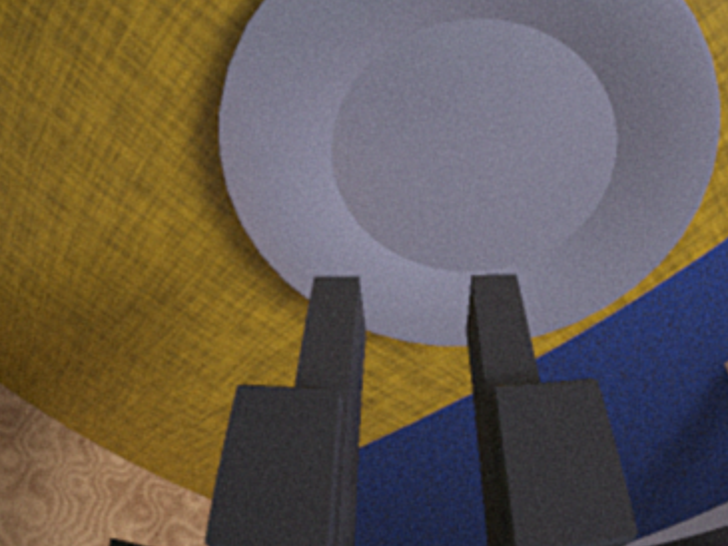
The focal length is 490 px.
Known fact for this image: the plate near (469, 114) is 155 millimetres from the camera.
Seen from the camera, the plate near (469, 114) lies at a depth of 155 millimetres.
